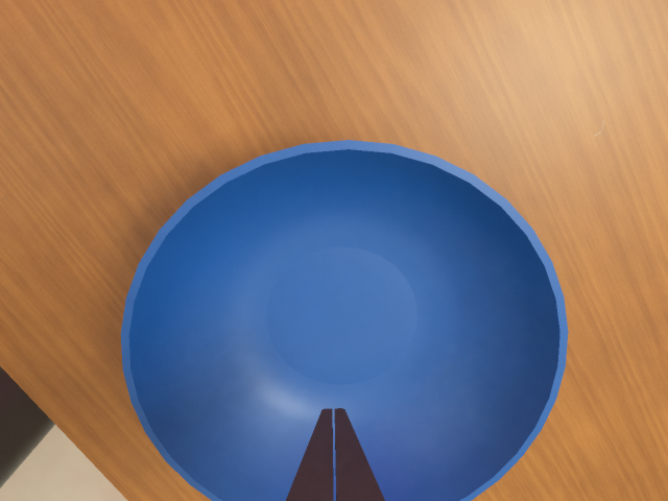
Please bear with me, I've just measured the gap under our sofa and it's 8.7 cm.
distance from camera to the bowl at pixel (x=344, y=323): 21.3 cm.
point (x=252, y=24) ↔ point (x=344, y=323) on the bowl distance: 13.4 cm.
